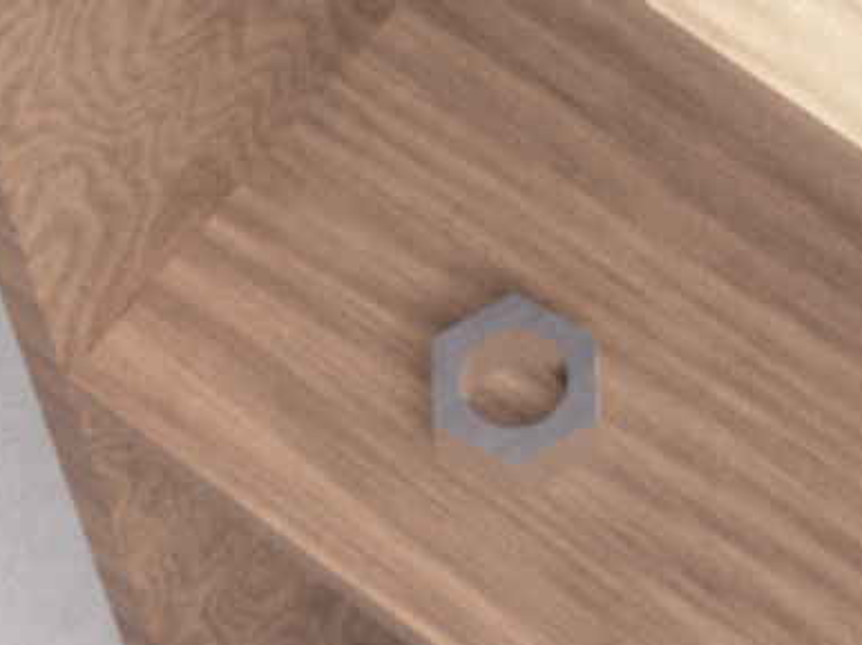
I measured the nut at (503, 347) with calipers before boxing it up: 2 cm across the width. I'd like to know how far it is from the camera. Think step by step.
True size = 2.0 cm (given)
Opposite edges: (434, 397), (597, 397)
Apparent size = 597 - 434 = 163 px
Focal length ≈ 4760 px
Depth = focal length * true size / apparent size = 4760 * 2.0 / 163 = 58.4 cm
